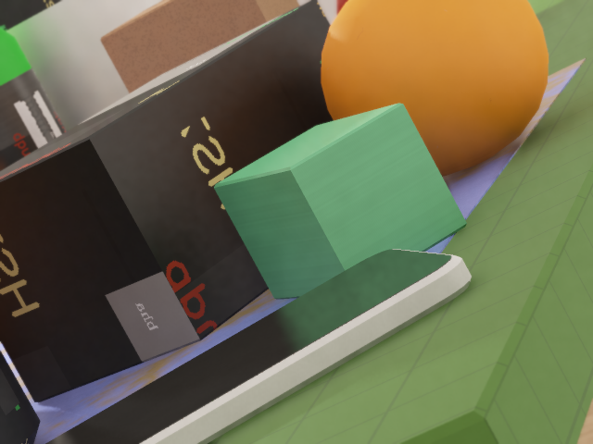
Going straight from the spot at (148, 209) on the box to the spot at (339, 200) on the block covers 8.3 centimetres.
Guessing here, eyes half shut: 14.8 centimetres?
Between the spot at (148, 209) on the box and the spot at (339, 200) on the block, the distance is 8.3 centimetres.
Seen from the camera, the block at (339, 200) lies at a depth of 64.6 centimetres.
